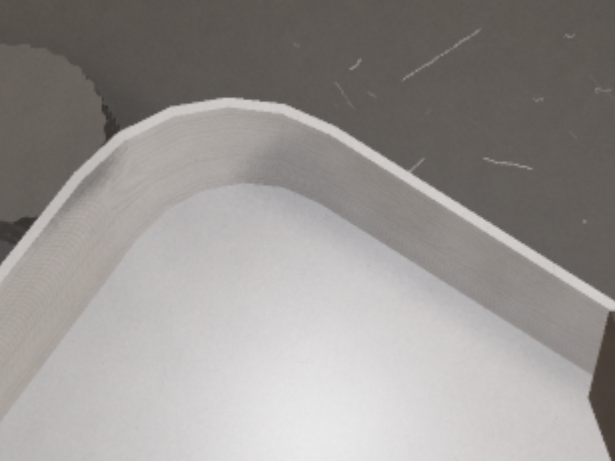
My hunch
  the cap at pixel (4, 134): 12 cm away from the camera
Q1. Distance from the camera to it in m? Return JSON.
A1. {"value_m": 0.167}

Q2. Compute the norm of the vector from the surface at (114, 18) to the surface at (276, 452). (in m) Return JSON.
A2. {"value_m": 0.13}

